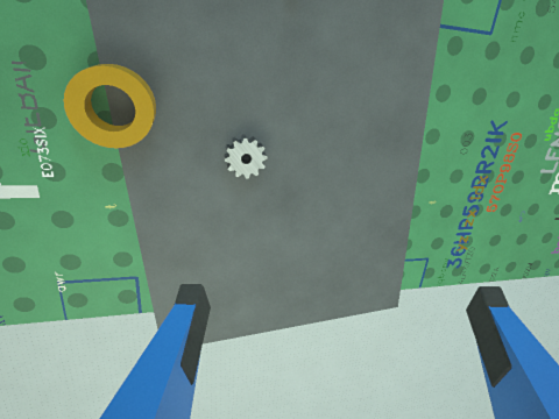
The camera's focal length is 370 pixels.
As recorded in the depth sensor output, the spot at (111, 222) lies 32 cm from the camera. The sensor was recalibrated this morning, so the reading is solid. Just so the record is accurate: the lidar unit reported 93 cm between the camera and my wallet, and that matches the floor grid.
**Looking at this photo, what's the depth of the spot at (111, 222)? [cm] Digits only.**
32

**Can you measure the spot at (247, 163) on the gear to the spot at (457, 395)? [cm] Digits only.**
225.3

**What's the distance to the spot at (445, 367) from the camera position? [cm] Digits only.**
186.3

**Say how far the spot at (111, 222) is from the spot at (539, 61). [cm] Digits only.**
41.9

